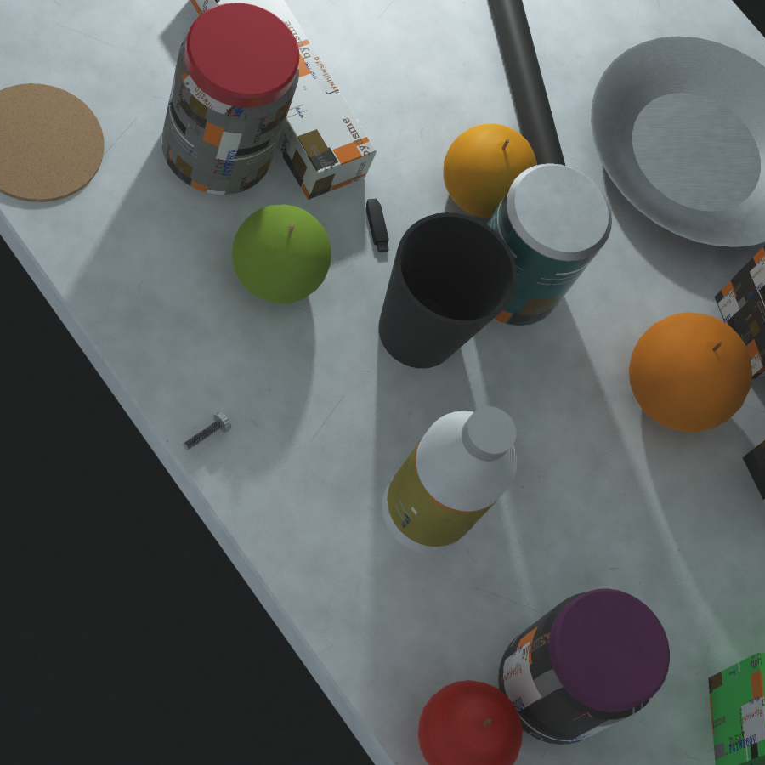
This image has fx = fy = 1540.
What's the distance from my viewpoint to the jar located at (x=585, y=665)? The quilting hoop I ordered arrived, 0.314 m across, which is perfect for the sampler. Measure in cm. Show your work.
Real span ≈ 7.6 cm
Edges: (553, 608), (617, 721)
Span in pixels = √((617 − 553)² + (721 − 608)²) = 130 px
Distance from the camera = focal length × real span / span in pixels = 1540 × 7.6 / 130 = 90.0 cm
